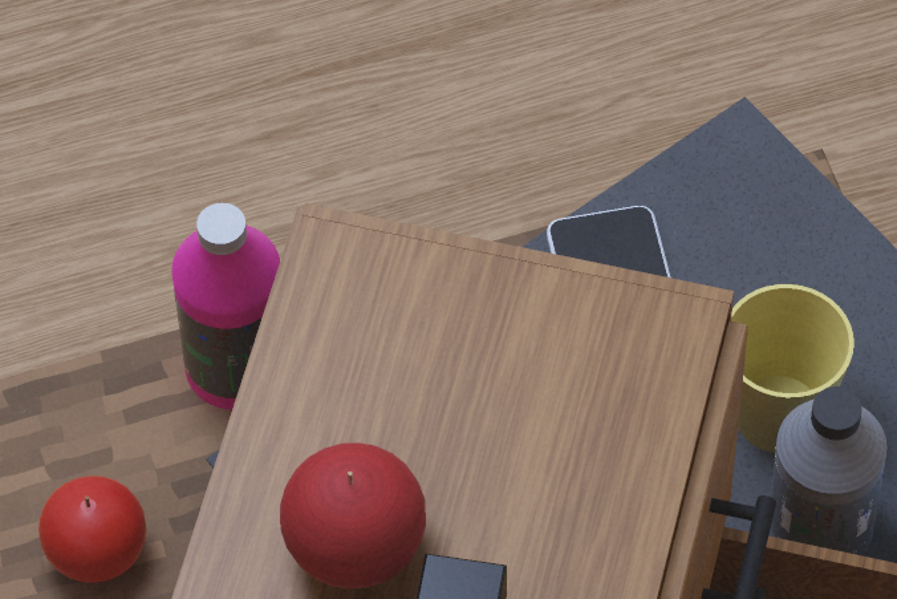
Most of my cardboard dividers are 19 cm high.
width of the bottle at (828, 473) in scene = 7 cm
